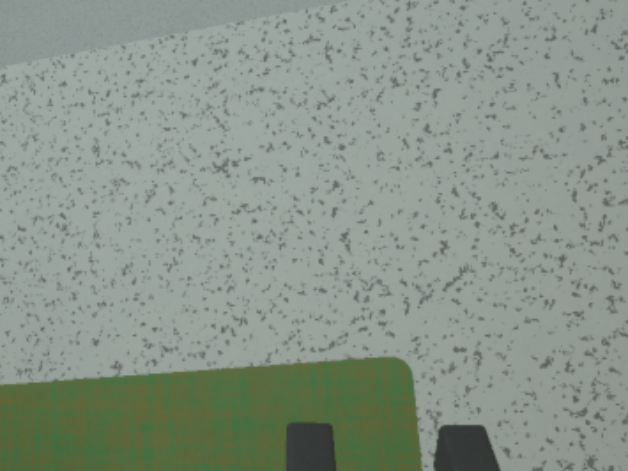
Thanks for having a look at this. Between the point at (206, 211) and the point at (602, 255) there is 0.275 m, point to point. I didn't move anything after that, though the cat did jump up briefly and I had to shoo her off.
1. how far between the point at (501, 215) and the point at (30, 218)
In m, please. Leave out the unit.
0.369
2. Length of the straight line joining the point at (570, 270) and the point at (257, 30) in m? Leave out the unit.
0.285
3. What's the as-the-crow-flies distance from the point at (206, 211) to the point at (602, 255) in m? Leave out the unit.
0.275
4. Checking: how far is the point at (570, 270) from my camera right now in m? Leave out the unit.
0.46
